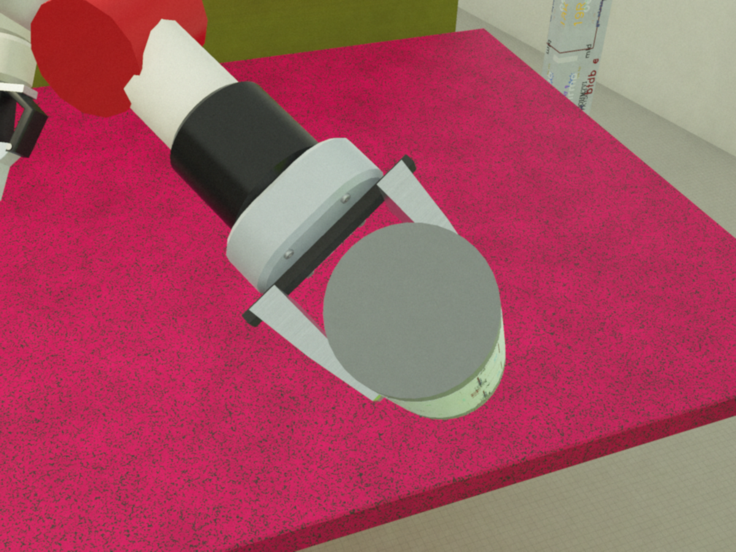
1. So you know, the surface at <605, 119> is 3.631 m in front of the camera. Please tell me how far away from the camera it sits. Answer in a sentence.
The range from the camera to the surface at <605, 119> is 3.631 m.
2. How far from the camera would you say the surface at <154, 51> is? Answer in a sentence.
In camera coordinates, the surface at <154, 51> has a depth of 0.486 m.
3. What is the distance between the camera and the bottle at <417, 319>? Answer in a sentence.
In camera coordinates, the bottle at <417, 319> has a depth of 0.351 m.
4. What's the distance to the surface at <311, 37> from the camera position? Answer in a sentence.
The camera is separated from the surface at <311, 37> by 1.724 m.
